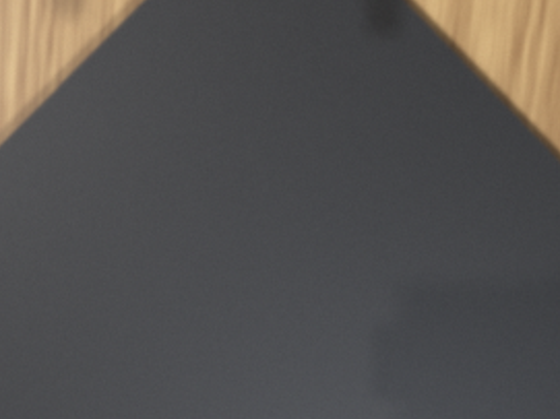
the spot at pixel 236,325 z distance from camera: 18.2cm.
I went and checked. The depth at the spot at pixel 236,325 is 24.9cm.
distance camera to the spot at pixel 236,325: 24.9cm.
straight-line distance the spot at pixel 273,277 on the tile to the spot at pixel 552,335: 6.3cm.
